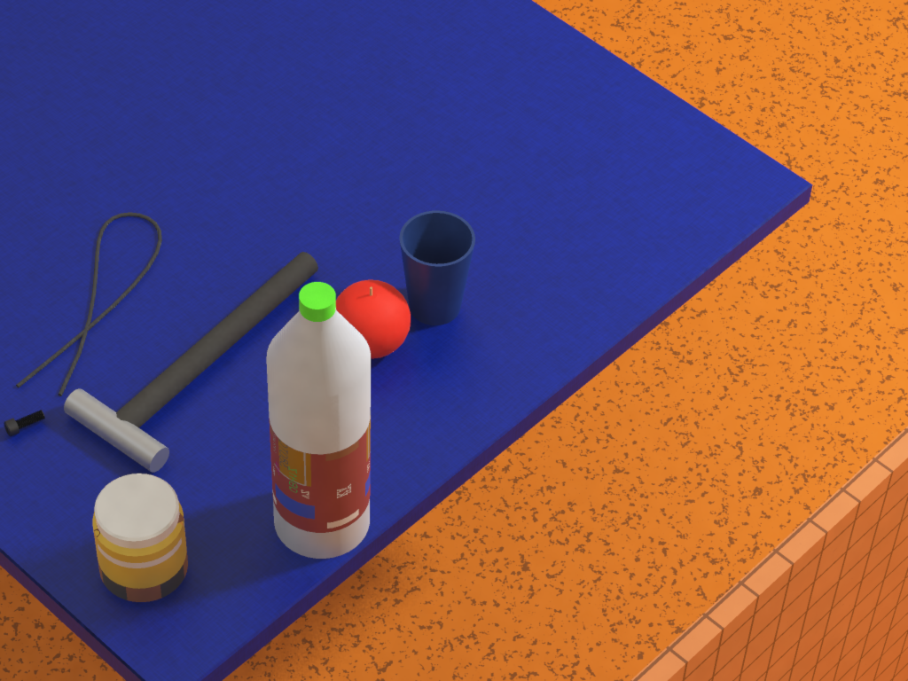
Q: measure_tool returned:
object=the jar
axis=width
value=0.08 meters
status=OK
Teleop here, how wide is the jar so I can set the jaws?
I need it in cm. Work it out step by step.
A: True size = 8.0 cm (given)
Answer: 8.0 cm
